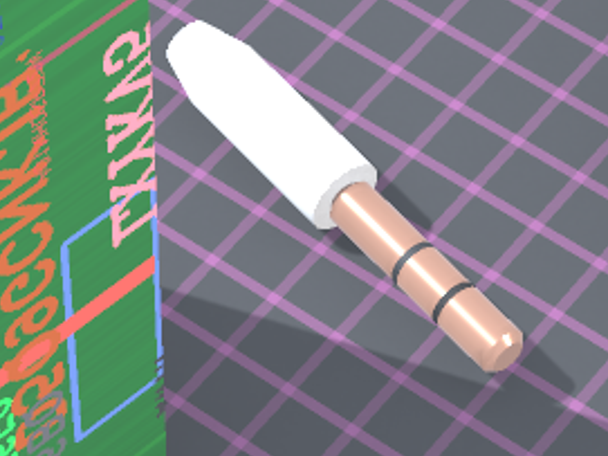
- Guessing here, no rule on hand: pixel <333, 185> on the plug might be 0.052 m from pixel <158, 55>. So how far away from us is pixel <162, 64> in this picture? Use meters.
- The range from the camera to pixel <162, 64> is 0.445 m.
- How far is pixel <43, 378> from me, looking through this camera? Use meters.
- Pixel <43, 378> sits 0.36 m from the camera.
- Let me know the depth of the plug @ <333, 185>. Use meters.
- The range from the camera to the plug @ <333, 185> is 0.422 m.
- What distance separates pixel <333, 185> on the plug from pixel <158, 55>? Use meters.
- The straight-line distance between pixel <333, 185> on the plug and pixel <158, 55> is 0.036 m.
